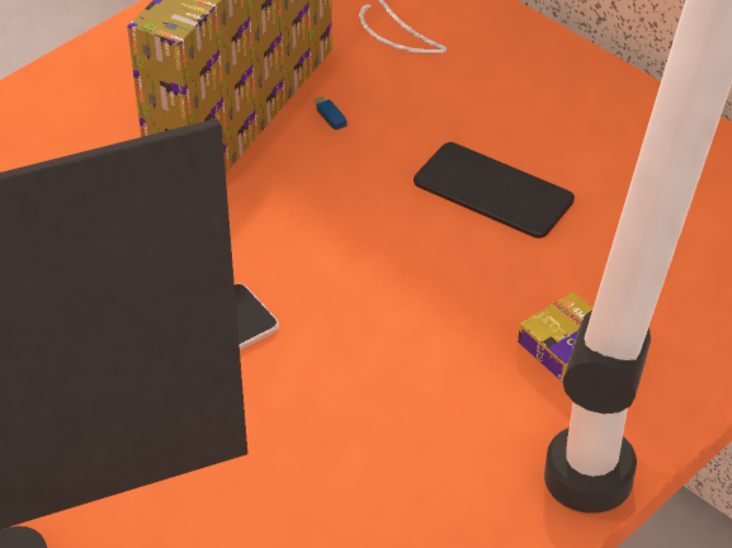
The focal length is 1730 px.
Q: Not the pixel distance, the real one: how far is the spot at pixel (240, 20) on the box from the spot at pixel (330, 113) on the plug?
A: approximately 7 inches
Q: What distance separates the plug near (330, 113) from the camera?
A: approximately 72.1 inches
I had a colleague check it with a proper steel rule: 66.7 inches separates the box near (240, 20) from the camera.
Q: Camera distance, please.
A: 66.7 inches
